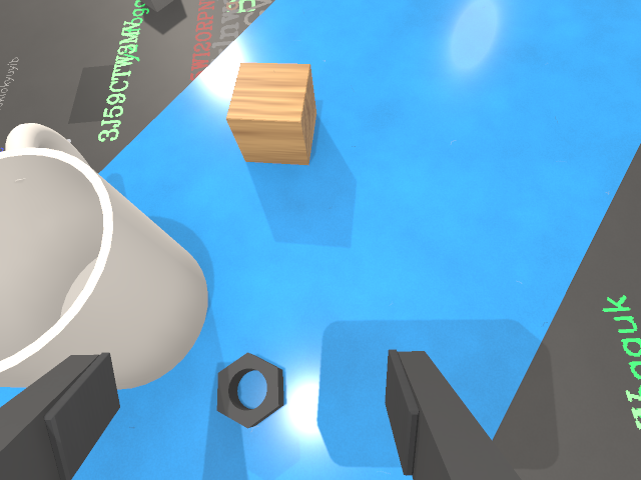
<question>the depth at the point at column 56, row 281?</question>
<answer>Roughly 0.182 m.</answer>
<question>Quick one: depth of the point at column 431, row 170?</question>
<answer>Looks like 0.205 m.</answer>
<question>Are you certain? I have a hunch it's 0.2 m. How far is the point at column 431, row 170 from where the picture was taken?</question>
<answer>Approximately 0.205 m.</answer>
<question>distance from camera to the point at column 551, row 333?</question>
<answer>The depth is 0.169 m.</answer>
